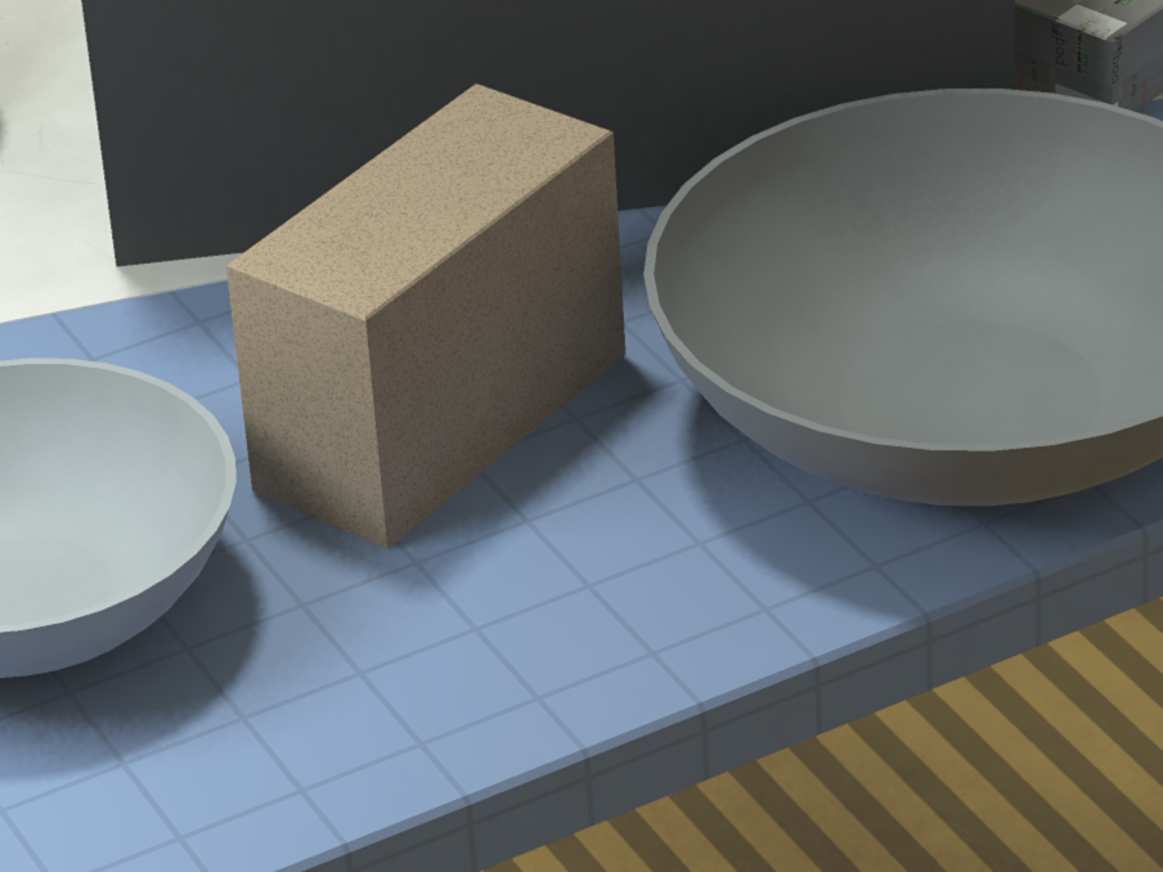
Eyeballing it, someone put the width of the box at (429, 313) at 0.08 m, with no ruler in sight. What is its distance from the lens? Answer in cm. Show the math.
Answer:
Physical span ≈ 10.1 cm
Opposite edges: (333, 189), (530, 431)
Span in the image = √((530 − 333)² + (431 − 189)²) = 312 px
Focal length ≈ 4690 px
Depth = focal length × physical span ÷ span in the image = 4690 × 10.1 ÷ 312 = 151.8 cm
